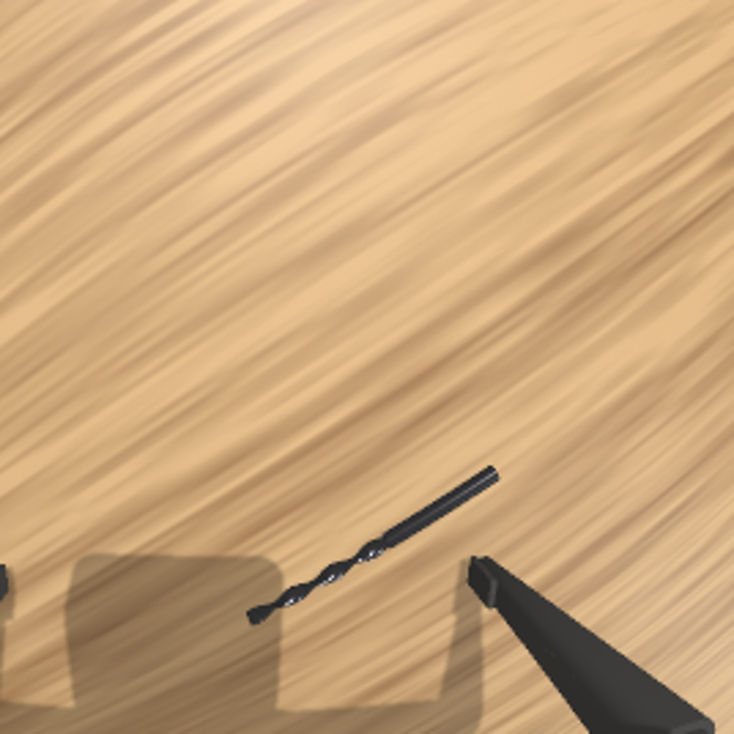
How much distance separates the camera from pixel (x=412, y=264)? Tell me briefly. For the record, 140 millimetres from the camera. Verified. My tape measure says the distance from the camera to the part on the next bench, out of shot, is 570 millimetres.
From what you told me, 140 millimetres.

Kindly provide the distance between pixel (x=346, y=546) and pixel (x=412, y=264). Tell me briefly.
It comes to 67 millimetres.

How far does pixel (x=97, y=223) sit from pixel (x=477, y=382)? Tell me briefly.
Straight line: 93 millimetres.

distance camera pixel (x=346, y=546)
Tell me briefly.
147 millimetres from the camera.

